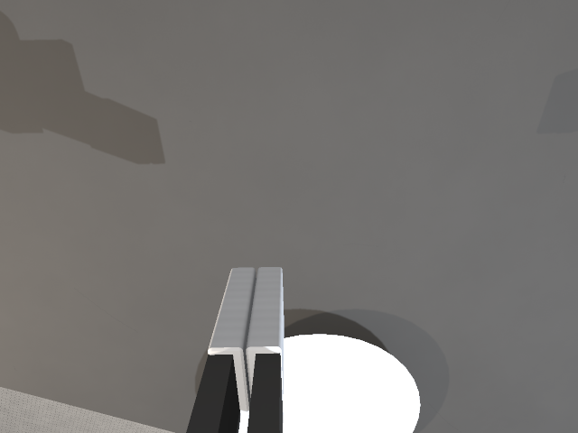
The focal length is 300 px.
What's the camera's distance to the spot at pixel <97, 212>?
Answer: Its depth is about 19.9 cm.
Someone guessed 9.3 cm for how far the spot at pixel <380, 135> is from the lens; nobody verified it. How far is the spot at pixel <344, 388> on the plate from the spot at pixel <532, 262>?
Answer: I get 17.5 cm.
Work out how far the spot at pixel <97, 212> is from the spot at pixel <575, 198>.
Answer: Approximately 31.8 cm.
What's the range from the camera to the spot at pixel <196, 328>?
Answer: The spot at pixel <196, 328> sits about 23.5 cm away.
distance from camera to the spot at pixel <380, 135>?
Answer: The depth is 18.4 cm.
